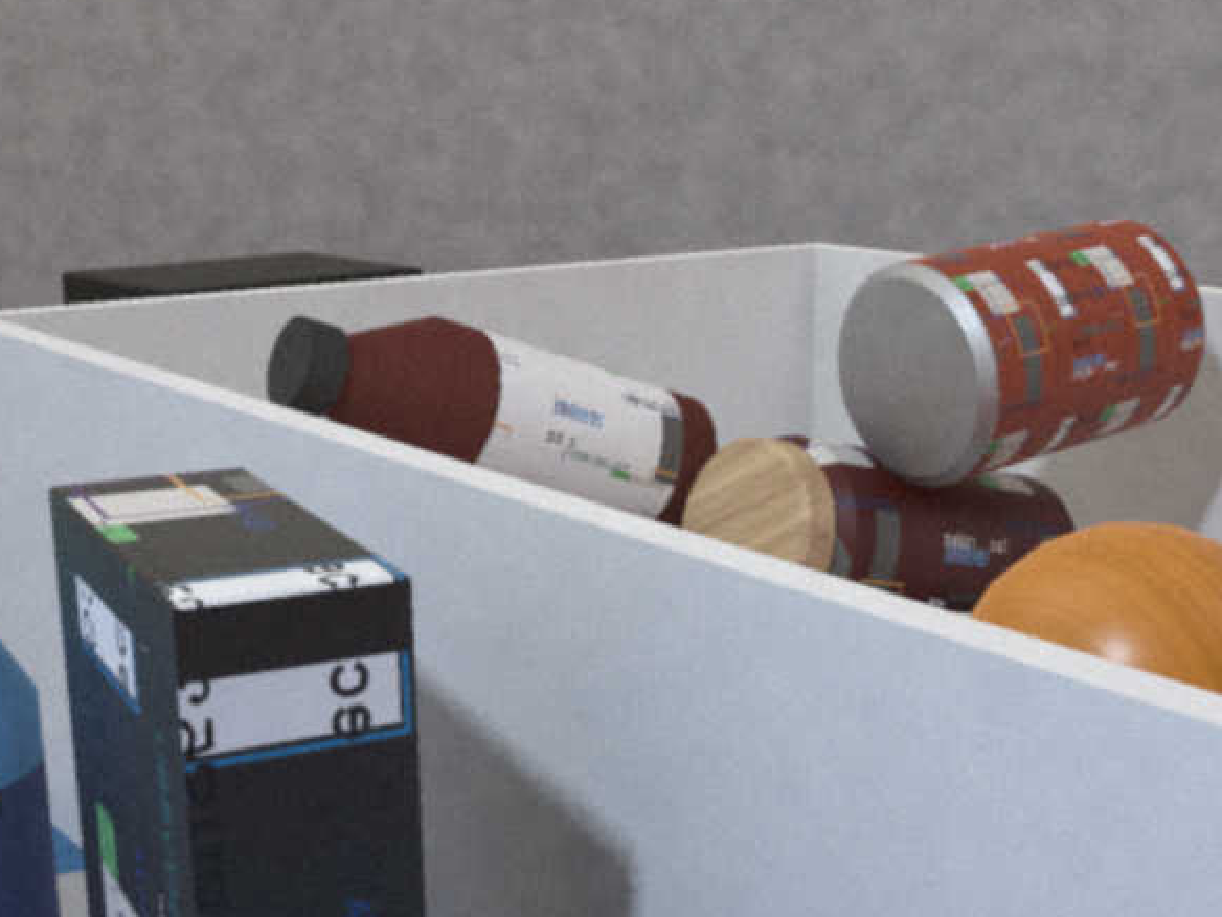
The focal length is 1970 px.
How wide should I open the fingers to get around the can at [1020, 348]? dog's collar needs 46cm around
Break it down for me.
Depth ~ 64.0 cm
Endpoints: (996, 244), (1048, 453)
Span in the image = sqrt((1048 - 996)**2 + (453 - 244)**2) = 215 px
True span = depth * span in the image / focal length = 64.0 * 215 / 1970 = 7.0 cm
